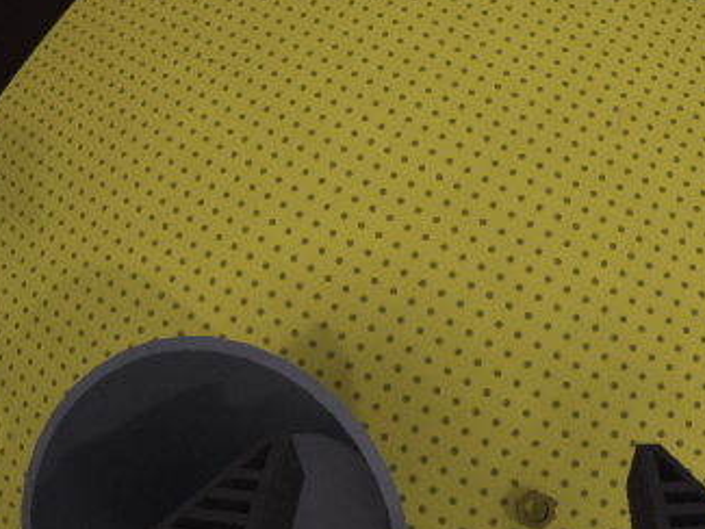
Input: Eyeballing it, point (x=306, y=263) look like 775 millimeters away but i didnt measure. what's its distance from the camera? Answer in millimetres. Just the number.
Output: 255
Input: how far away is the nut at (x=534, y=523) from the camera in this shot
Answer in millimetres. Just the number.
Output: 208
